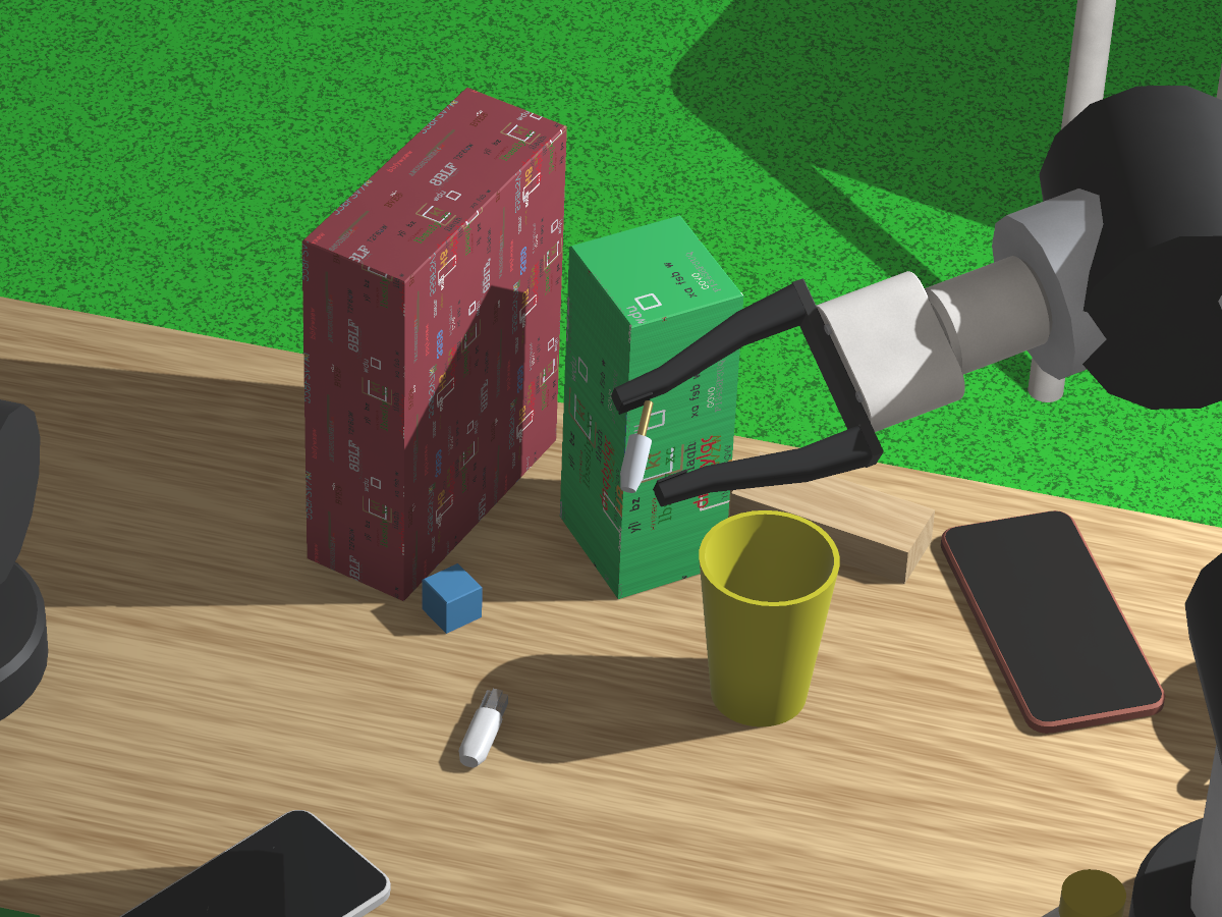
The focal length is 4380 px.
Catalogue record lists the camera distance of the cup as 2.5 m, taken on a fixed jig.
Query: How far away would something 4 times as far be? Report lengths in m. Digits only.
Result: 10
